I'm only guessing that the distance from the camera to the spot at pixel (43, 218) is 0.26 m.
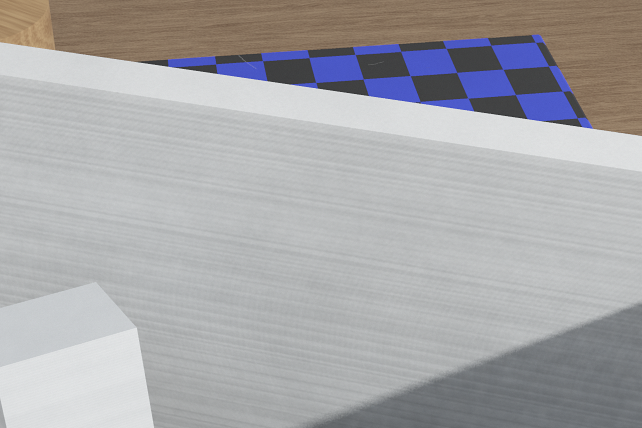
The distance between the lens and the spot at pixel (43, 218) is 0.31 m.
